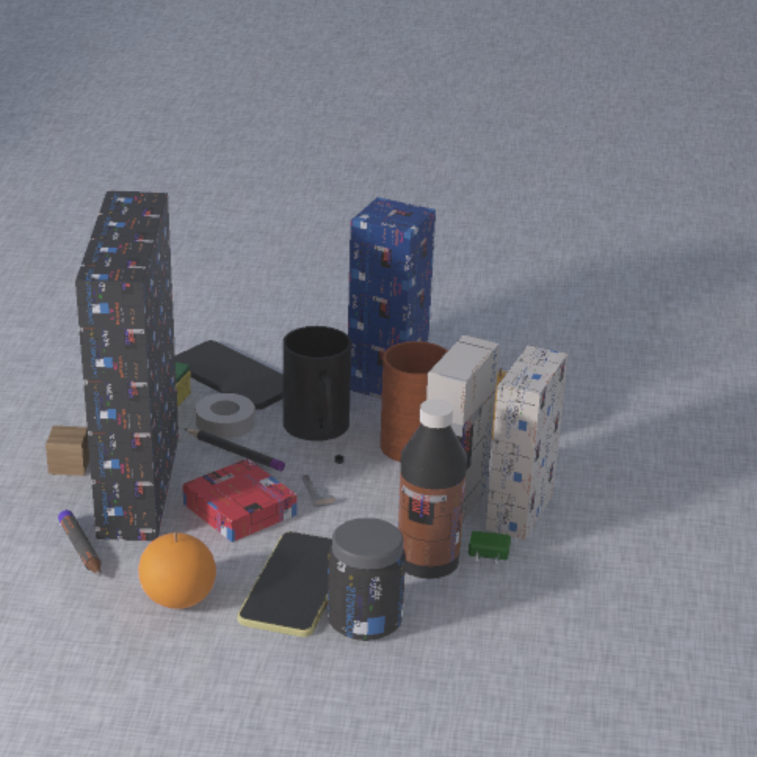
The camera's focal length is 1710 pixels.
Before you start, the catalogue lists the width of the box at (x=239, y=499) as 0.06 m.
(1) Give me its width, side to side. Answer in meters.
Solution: 0.06
